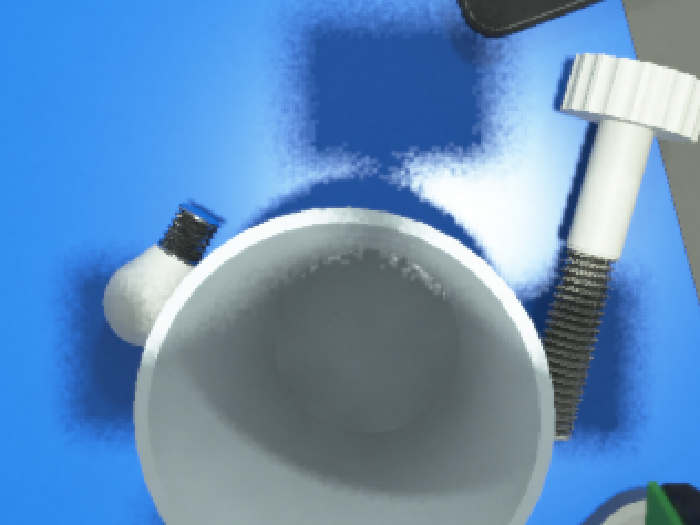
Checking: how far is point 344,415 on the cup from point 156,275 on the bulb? Approximately 71 millimeters.
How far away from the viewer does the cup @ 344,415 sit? Approximately 307 millimeters.
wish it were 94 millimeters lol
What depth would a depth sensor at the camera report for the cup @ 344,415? Maybe 307 millimeters.
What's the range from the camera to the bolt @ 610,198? It's roughly 272 millimeters from the lens.
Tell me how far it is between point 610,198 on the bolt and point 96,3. approx 163 millimeters
